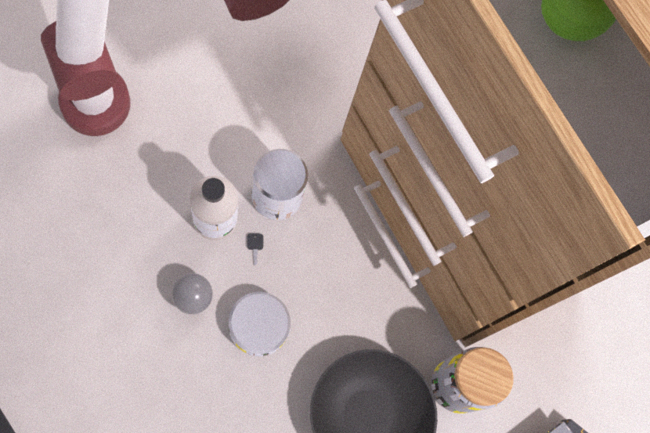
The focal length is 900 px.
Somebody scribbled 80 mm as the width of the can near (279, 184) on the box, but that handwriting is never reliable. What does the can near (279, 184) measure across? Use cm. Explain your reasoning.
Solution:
Depth ~ 120.3 cm
Endpoints: (253, 182), (305, 186)
Span in the image = sqrt((305 - 253)**2 + (186 - 182)**2) = 52 px
Actual span = depth * span in the image / focal length = 120.3 * 52 / 900 = 7.0 cm
